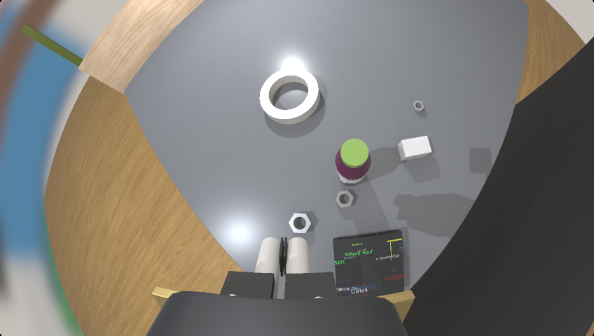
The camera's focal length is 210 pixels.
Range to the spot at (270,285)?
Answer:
9 cm
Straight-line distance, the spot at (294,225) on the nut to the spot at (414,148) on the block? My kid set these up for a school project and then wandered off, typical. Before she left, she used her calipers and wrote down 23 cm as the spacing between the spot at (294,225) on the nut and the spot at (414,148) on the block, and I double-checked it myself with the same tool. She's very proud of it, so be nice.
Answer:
23 cm
